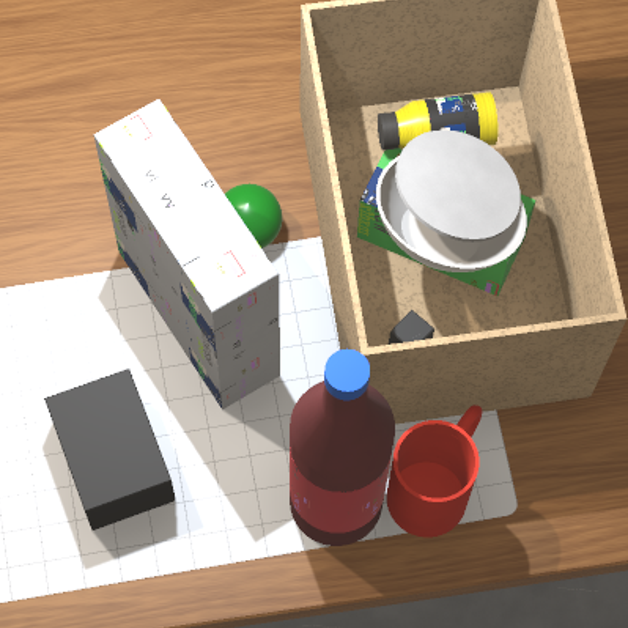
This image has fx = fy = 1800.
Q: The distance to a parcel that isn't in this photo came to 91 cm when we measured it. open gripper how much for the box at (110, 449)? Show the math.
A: Distance ≈ 142.4 cm
Edges: (67, 464), (153, 433)
Apparent size = √((153 − 67)² + (464 − 433)²) = 91 px
True size = distance × apparent size ÷ focal length = 142.4 × 91 ÷ 1800 = 7.2 cm
